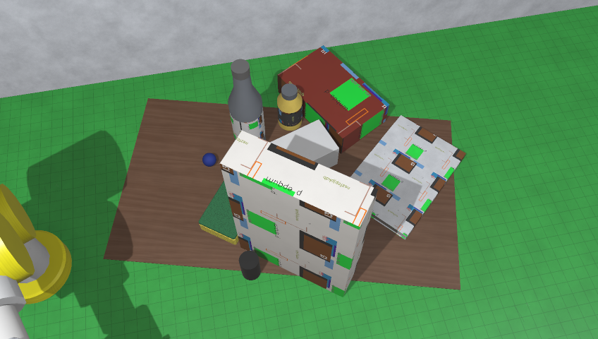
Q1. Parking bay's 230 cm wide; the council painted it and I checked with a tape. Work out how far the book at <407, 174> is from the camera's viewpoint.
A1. 102.6 cm

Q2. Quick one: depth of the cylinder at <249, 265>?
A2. 89.6 cm

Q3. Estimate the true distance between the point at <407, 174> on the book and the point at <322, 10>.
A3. 52.7 cm

